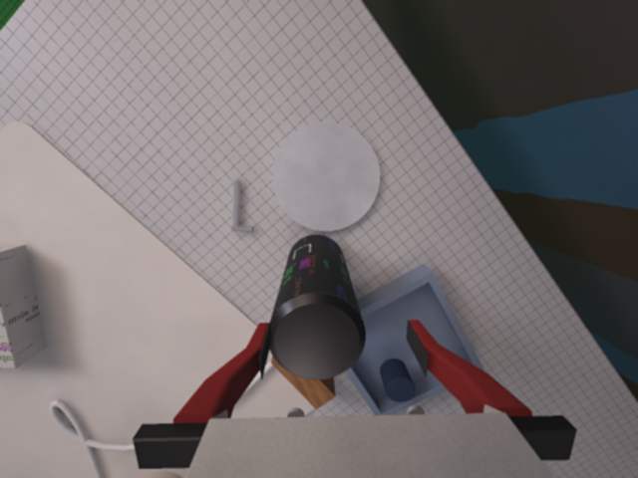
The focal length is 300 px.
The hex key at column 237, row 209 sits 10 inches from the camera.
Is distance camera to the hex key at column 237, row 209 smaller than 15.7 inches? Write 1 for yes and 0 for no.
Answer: 1
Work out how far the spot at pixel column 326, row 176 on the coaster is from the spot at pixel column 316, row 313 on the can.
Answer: around 5.4 inches
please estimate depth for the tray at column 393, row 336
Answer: around 11.4 inches
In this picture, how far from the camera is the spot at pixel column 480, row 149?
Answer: around 17.1 inches
